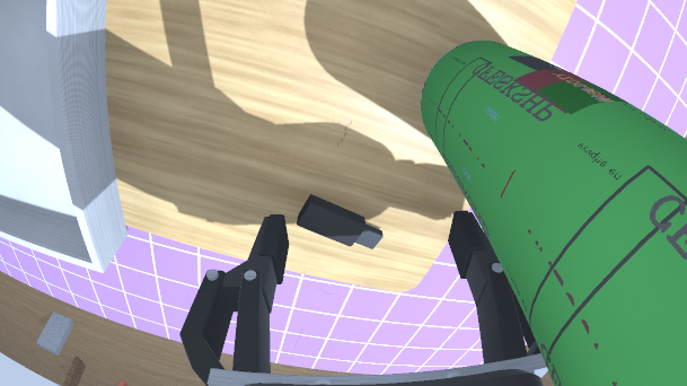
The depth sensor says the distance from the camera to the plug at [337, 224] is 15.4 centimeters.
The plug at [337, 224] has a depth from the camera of 15.4 centimeters.
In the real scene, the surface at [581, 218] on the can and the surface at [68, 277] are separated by 30.6 centimeters, point to point.
